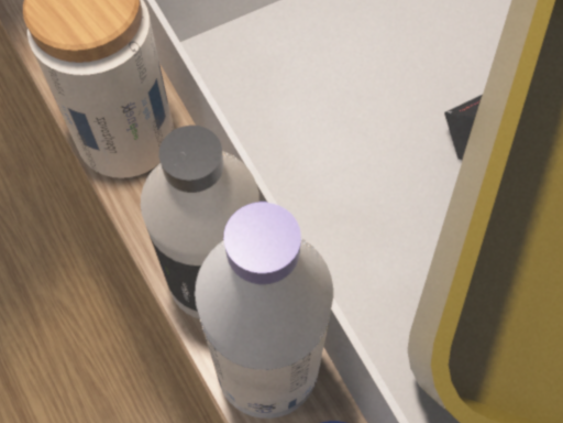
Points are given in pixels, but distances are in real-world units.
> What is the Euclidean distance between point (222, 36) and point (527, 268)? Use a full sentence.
The segment joining point (222, 36) and point (527, 268) has a length of 0.292 m.
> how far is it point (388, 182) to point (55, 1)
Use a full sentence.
The distance from point (388, 182) to point (55, 1) is 0.249 m.
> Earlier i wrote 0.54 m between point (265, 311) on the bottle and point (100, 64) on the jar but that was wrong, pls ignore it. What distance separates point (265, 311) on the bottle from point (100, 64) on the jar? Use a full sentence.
The segment joining point (265, 311) on the bottle and point (100, 64) on the jar has a length of 0.185 m.
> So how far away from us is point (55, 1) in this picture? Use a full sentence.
Along the camera's viewing axis, point (55, 1) is 0.41 m out.
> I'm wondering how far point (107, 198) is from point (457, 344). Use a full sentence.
Between point (457, 344) and point (107, 198), the distance is 0.256 m.
